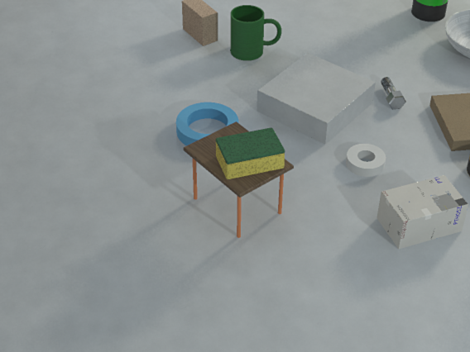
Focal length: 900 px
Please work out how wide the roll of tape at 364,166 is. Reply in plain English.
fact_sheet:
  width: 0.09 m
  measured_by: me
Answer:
0.09 m
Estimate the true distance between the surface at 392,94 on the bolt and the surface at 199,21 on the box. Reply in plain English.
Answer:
It comes to 0.56 m.
